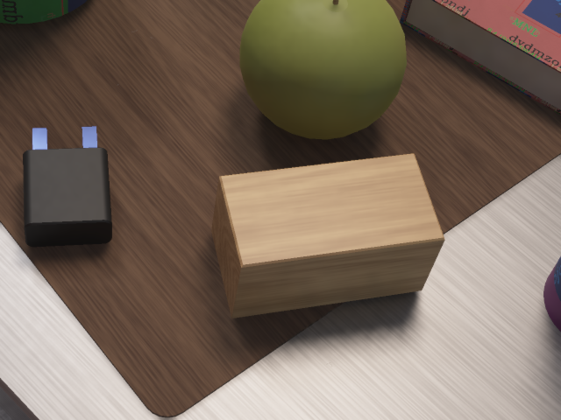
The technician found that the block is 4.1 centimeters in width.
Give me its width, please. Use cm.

It's 4.1 centimeters.

